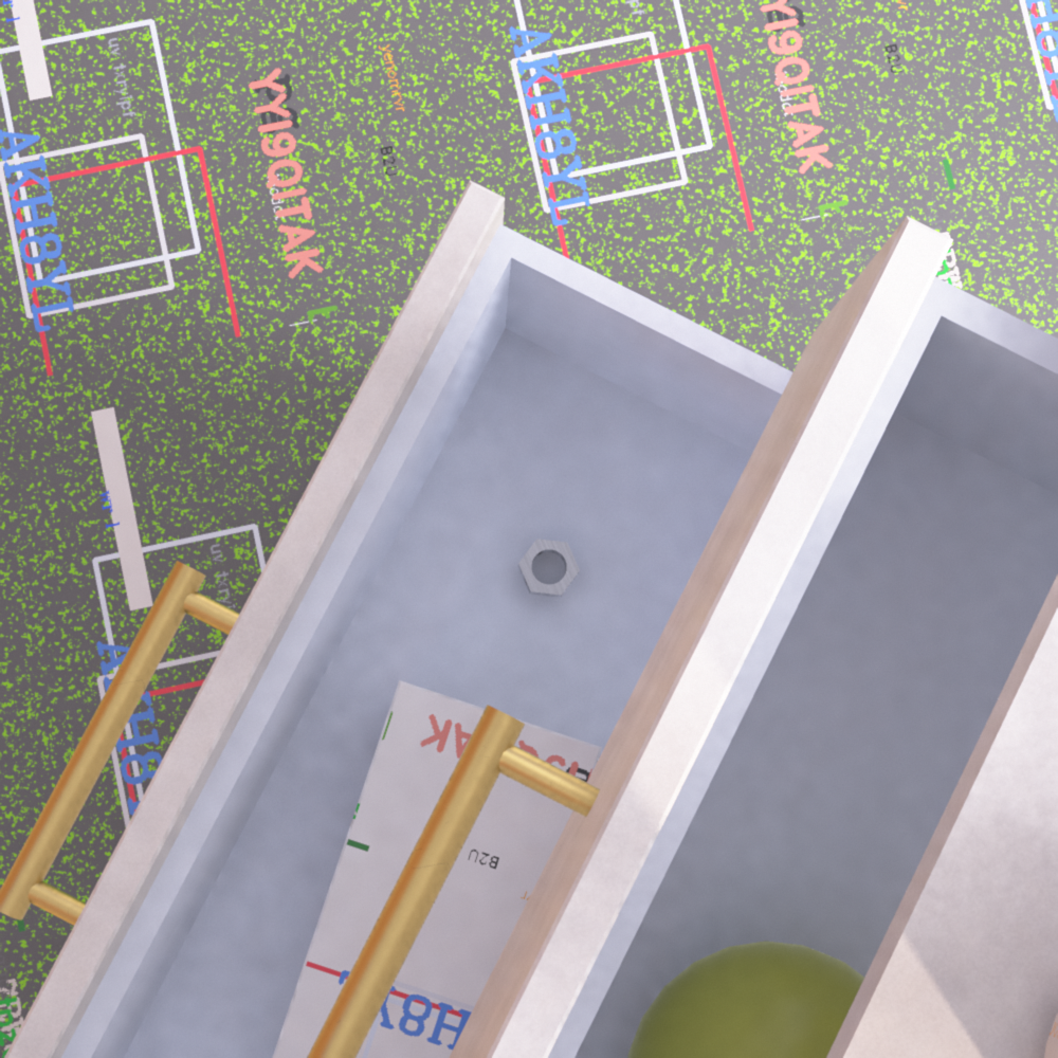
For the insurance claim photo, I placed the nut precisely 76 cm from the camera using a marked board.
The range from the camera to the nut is 76 cm.
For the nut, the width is 2 cm.
